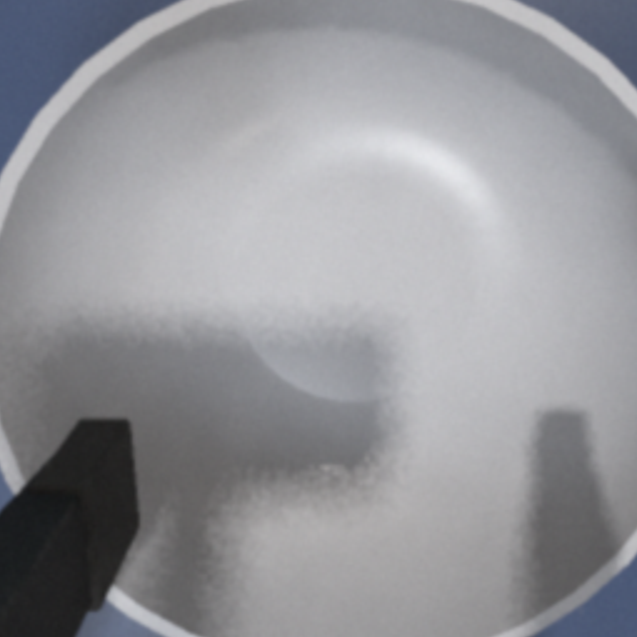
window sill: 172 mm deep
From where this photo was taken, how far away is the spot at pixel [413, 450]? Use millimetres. It's about 204 mm away.
